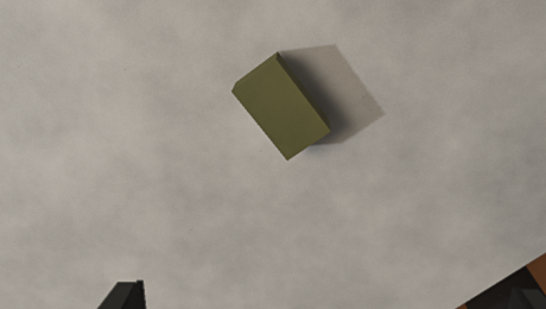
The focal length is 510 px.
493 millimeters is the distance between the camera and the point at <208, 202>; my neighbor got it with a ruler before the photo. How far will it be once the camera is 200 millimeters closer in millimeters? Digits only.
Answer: 293
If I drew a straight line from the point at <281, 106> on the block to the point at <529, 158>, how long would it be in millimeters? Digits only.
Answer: 235
